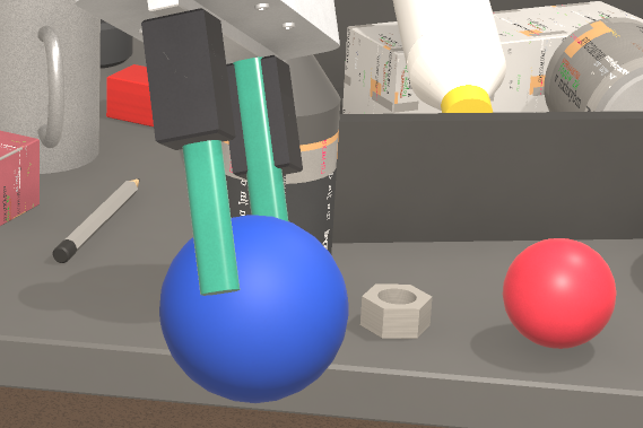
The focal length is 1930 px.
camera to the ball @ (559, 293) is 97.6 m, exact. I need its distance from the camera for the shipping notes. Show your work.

97.6 m can't be right, so I'll go by the picture.
Actual size ≈ 5.5 cm
Edges: (503, 293), (615, 293)
Size in pixels = 615 - 503 = 112 px
Distance = focal length · actual size / size in pixels = 1930 · 5.5 / 112 = 94.8 cm
